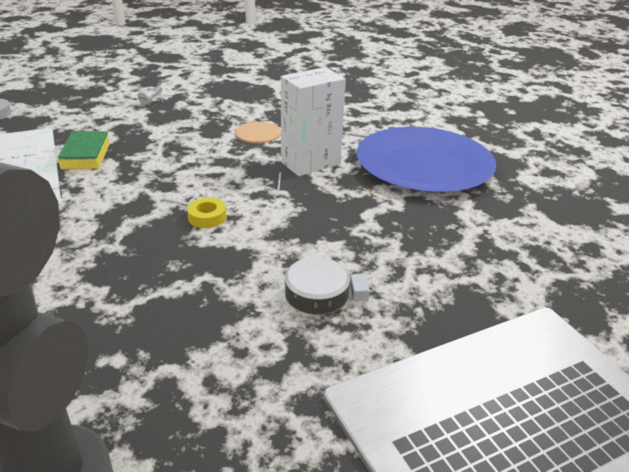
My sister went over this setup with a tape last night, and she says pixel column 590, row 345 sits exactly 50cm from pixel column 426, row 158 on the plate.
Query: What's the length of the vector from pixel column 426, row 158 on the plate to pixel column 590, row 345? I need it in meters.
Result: 0.5 metres.
